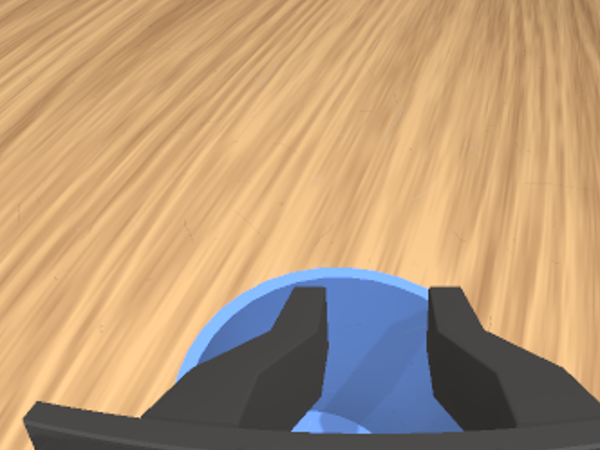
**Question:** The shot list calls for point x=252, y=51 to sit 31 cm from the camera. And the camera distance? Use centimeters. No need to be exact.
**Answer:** 36

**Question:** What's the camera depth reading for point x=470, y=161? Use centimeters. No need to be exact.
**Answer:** 31

